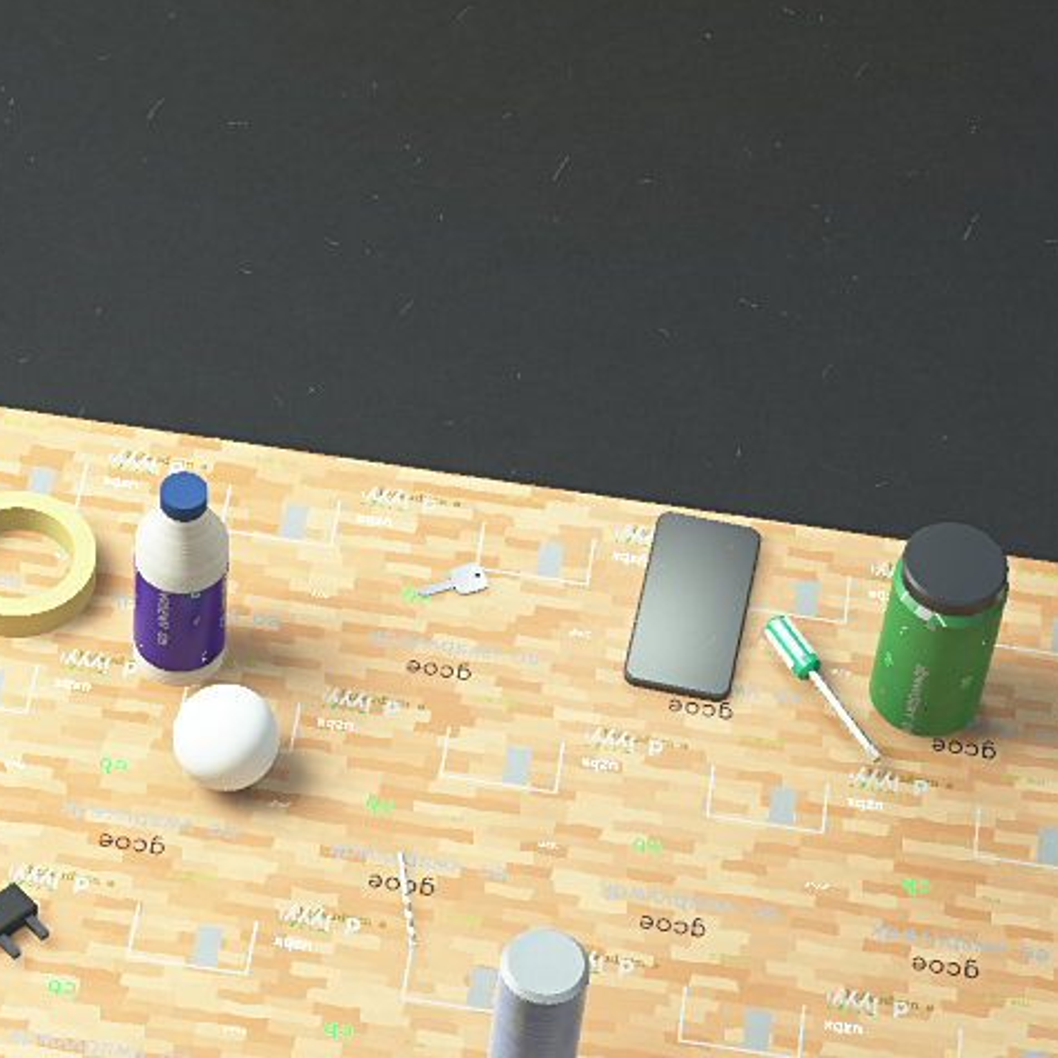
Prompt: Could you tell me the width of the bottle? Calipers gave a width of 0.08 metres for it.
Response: 0.08 metres

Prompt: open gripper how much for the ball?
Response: 0.09 metres

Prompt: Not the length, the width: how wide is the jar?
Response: 0.1 metres

